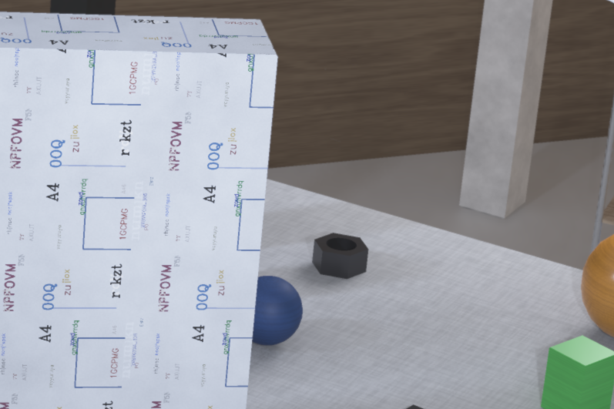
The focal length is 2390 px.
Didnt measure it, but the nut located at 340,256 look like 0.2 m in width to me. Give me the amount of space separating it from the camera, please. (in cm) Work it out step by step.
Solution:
Real size ≈ 3.6 cm
Endpoints: (312, 252), (367, 258)
Size in the image = √((367 - 312)² + (258 - 252)²) = 55 px
Distance = focal length × real size / size in the image = 2390 × 3.6 / 55 = 156.4 cm
